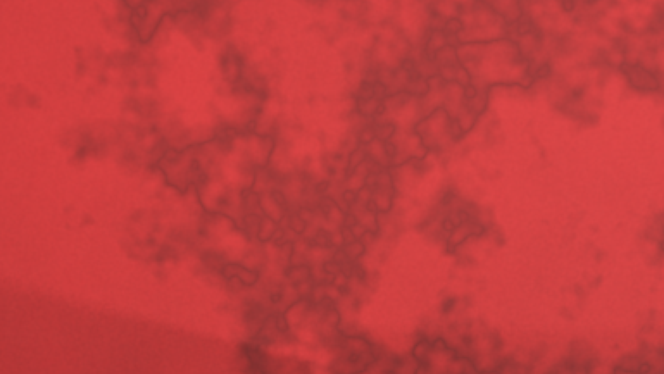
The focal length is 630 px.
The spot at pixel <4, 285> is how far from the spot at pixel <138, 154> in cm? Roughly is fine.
Approximately 4 cm
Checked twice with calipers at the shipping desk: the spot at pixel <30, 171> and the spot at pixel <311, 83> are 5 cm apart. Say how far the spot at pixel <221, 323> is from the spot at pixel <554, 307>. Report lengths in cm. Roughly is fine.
Approximately 6 cm
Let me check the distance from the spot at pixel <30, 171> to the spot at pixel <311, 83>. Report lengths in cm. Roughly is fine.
5 cm
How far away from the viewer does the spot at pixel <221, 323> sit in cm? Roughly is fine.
Approximately 11 cm
